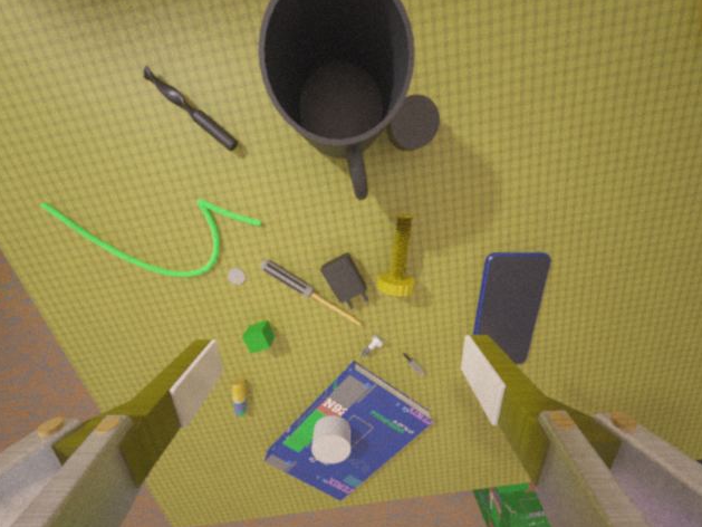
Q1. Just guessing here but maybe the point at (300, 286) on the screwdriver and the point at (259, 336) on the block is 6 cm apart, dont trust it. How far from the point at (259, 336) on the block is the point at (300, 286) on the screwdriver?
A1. 7 cm

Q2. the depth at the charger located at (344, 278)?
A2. 27 cm

